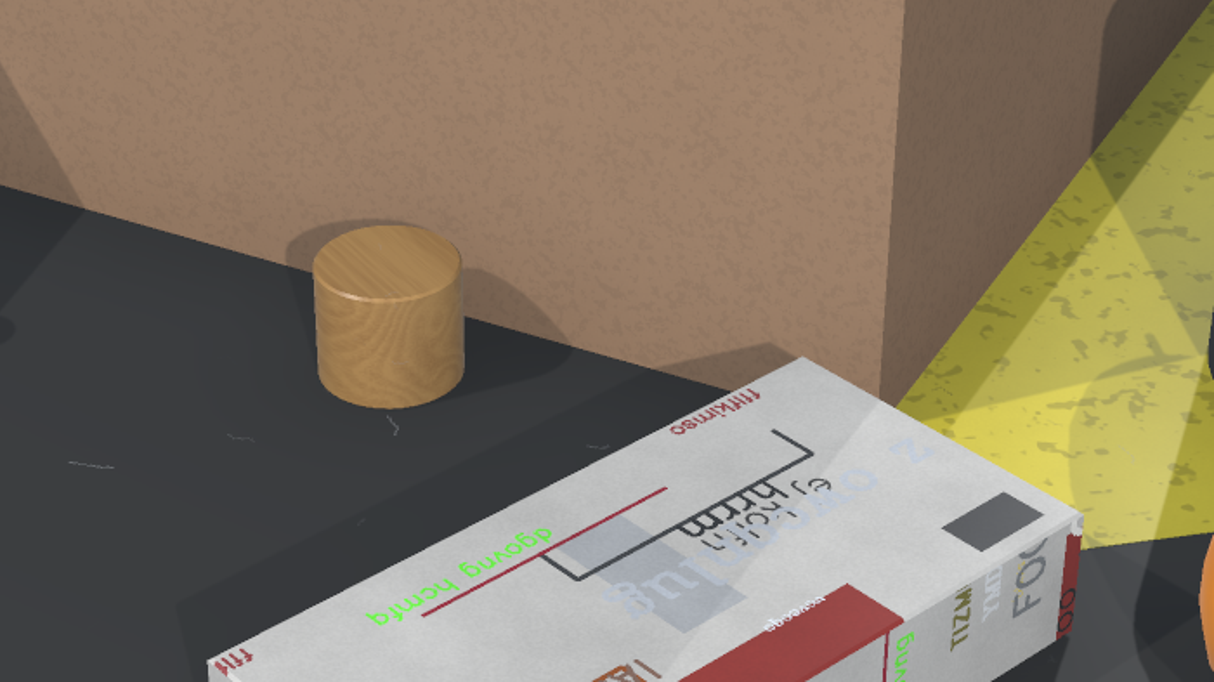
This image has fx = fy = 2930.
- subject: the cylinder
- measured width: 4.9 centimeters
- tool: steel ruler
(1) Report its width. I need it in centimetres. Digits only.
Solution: 4.9
